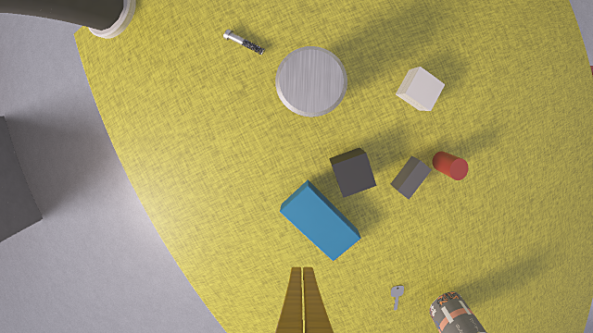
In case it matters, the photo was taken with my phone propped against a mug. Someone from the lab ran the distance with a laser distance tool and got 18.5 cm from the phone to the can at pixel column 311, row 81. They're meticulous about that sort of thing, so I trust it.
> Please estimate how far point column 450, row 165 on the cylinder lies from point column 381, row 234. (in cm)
Straight line: 11 cm.
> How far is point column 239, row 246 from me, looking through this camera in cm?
That's 31.1 cm.
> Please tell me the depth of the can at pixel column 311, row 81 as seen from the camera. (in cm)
It's 18.5 cm.
